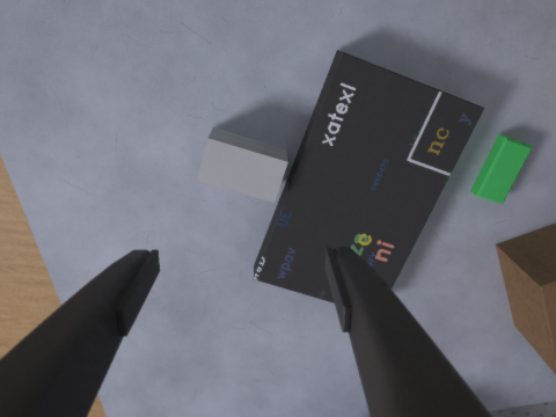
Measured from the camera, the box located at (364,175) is 29 centimeters away.
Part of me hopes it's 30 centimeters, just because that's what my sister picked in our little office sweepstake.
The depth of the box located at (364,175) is 29 centimeters.
